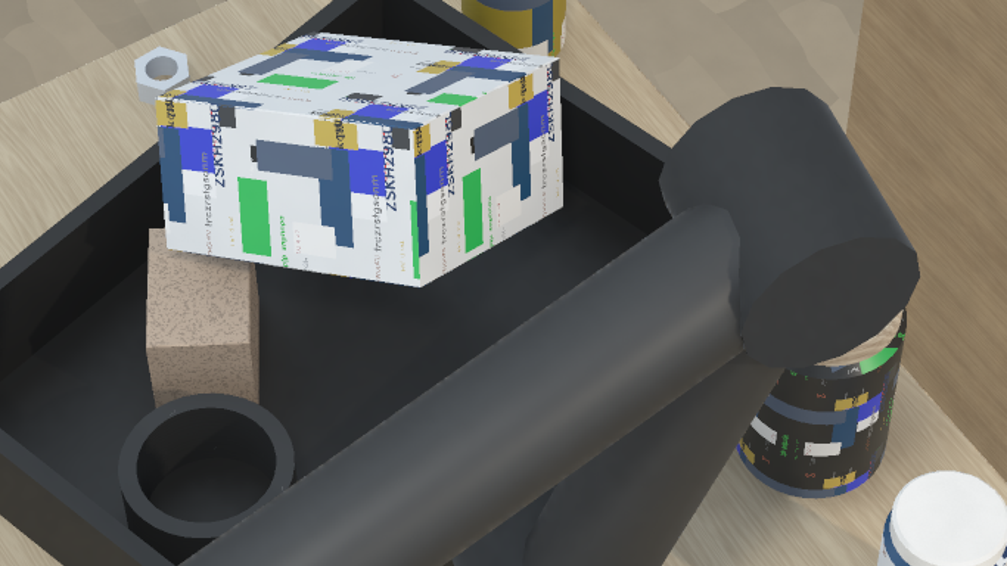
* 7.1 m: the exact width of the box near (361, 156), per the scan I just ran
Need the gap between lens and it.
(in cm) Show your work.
7.1 m can't be right, so I'll go by the picture.
Real span ≈ 22.8 cm
Edges: (158, 137), (562, 180)
Span in the image = √((562 - 158)² + (180 - 137)²) = 406 px
Focal length ≈ 2980 px
Depth = focal length × real span / span in the image = 2980 × 22.8 / 406 = 167.3 cm
